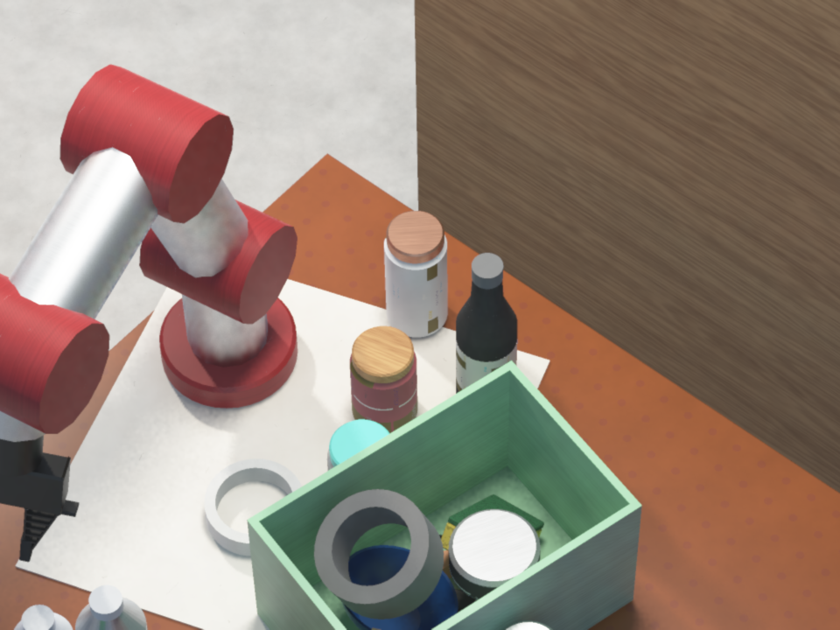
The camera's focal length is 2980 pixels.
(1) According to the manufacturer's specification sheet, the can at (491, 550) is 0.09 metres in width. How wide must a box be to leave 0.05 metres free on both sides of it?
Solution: That would be 0.19 metres.
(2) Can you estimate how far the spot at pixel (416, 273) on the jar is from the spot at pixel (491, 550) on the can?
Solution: 0.34 metres
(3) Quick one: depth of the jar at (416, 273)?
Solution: Depth: 3.01 metres.
